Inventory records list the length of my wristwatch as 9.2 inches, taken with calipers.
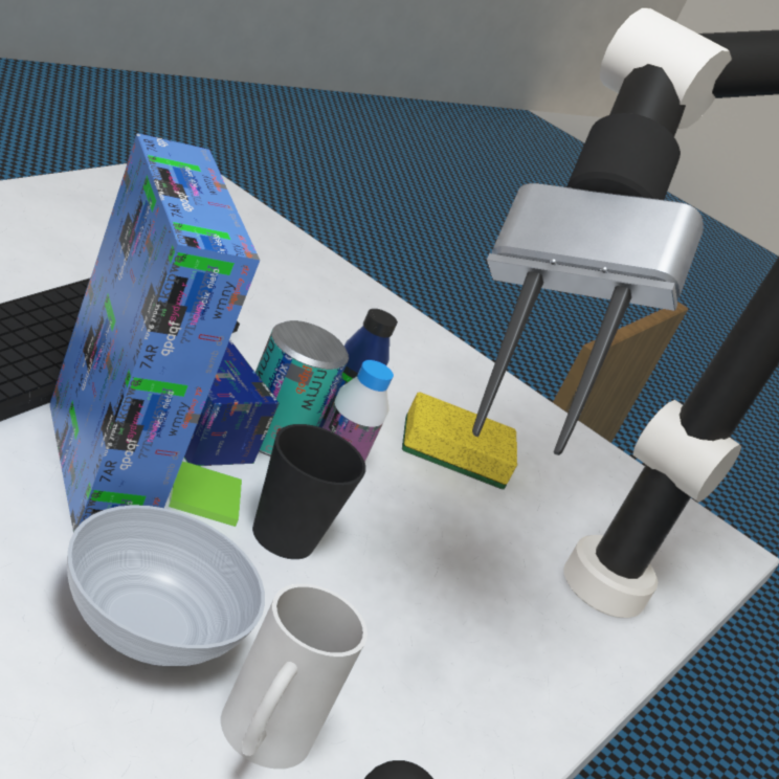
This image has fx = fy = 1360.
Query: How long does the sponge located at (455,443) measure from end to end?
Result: about 4.6 inches
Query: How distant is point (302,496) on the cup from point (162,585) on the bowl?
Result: about 5.3 inches
